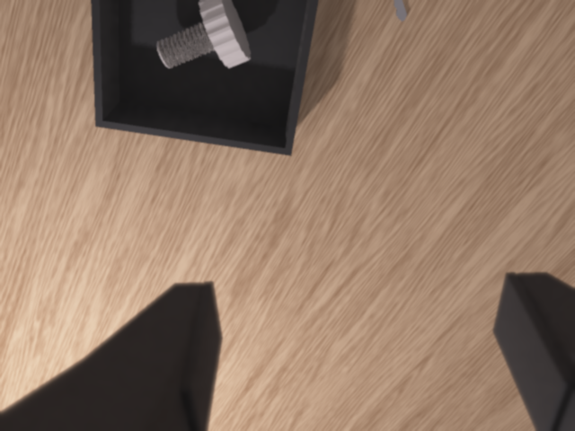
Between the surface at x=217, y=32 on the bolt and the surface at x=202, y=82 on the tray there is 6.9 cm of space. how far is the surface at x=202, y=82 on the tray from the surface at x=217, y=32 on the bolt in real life 6.9 cm
